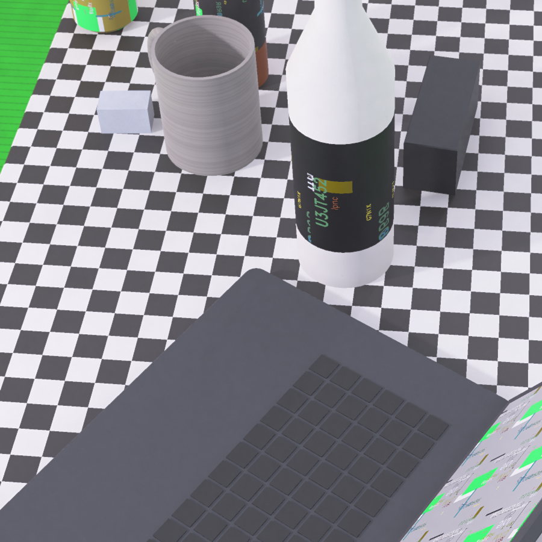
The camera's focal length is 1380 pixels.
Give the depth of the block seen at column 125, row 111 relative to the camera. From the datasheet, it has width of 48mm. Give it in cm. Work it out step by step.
True size ≈ 4.8 cm (as stated)
Endpoints: (97, 112), (153, 111)
Apparent size = √((153 - 97)² + (112 - 111)²) = 56 px
Depth = focal length × true size / apparent size = 1380 × 4.8 / 56 = 118.3 cm
